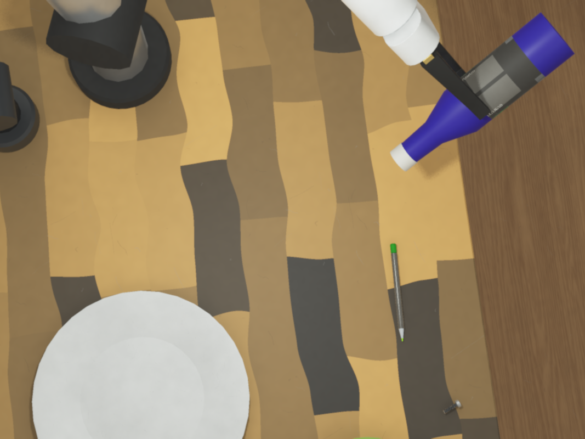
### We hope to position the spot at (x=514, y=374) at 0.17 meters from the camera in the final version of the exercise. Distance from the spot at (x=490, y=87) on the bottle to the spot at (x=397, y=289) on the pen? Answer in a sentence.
I'd say 0.29 meters.

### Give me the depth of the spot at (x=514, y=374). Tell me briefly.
Approximately 2.12 meters.

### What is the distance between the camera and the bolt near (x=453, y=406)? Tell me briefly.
About 1.35 meters.

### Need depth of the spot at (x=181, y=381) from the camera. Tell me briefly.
About 1.35 meters.

